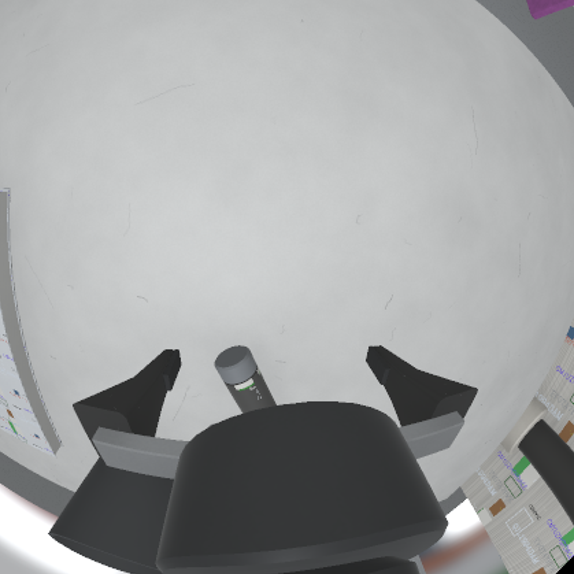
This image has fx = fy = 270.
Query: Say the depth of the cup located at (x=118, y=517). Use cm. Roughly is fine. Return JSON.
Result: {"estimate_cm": 8}
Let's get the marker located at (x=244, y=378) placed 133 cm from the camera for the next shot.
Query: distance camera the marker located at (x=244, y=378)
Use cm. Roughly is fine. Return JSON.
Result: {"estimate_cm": 11}
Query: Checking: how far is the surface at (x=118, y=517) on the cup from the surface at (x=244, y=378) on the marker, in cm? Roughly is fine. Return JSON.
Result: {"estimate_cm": 11}
